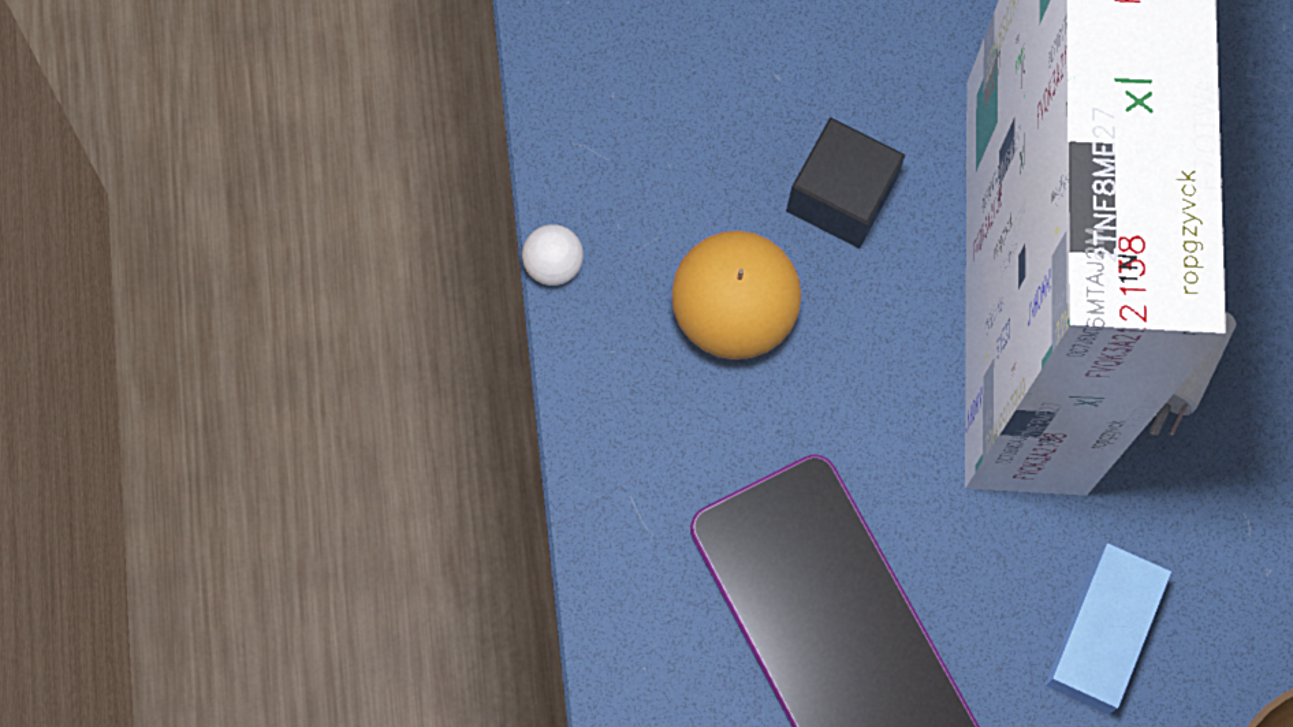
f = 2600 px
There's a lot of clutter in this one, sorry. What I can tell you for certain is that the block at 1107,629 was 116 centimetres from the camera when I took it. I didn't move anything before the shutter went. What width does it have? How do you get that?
Distance from the camera = 116.0 cm, as given
Edge pixels: (1073, 614), (1143, 642)
Size in the image = √((1143 − 1073)² + (642 − 614)²) = 75 px
Actual size = distance from the camera × size in the image / focal length = 116.0 × 75 / 2600 = 3.3 cm
